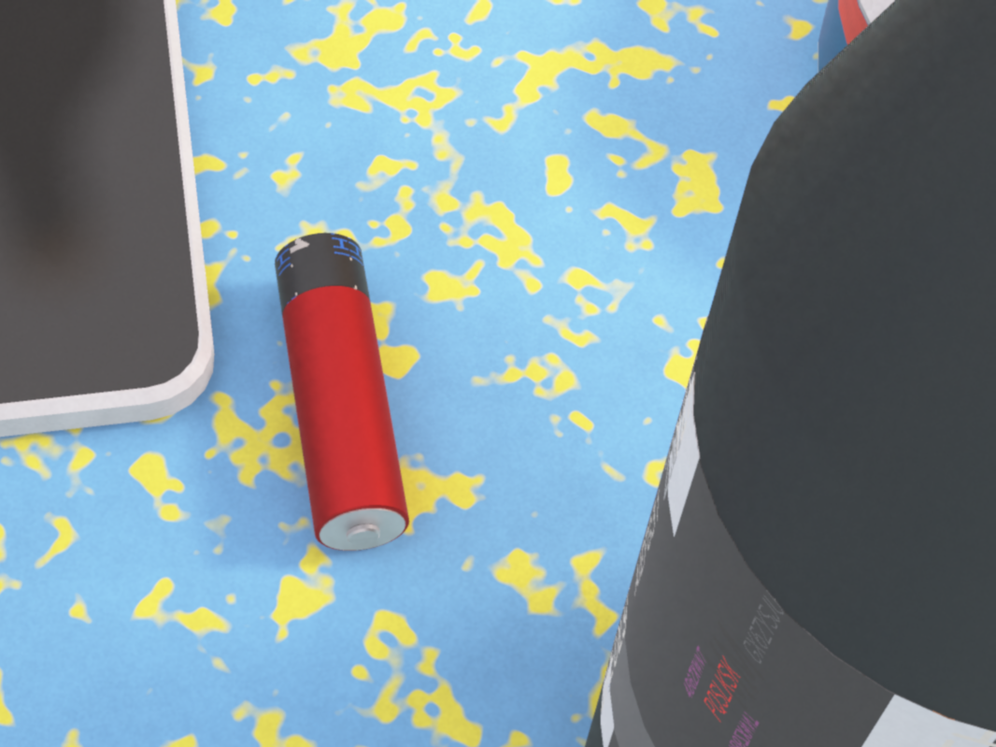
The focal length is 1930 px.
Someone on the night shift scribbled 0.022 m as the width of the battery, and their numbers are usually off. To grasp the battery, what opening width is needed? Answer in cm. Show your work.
Depth: about 29.5 cm
Edge pixels: (294, 398), (384, 384)
Apparent size = sqrt((384 - 294)^2 + (398 - 384)^2) = 91 px
Physical size = depth * apparent size / focal length = 29.5 * 91 / 1930 = 1.4 cm
